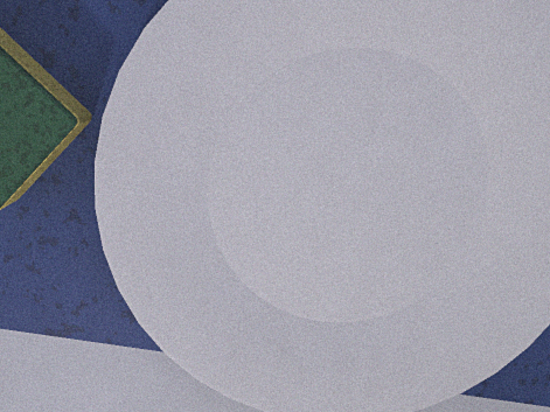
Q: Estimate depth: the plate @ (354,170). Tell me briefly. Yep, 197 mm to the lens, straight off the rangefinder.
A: The camera is 197 mm from the plate @ (354,170).
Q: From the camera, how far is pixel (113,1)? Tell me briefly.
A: 178 mm from the camera.
